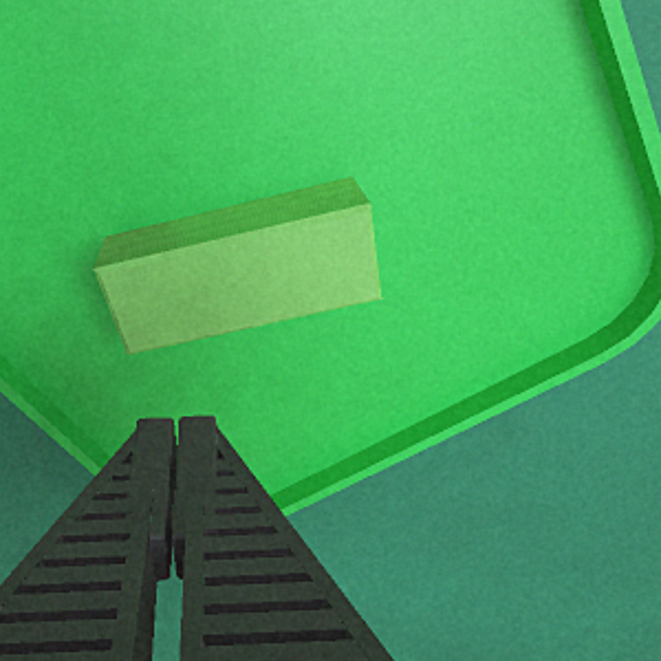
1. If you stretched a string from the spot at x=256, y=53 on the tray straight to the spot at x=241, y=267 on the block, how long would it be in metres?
0.05 m
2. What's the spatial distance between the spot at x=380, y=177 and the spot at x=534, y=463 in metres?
0.126 m
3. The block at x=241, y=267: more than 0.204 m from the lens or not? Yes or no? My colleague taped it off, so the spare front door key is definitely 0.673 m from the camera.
no
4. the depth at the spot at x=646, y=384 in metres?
0.222 m
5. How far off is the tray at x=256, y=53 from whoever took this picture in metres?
0.142 m
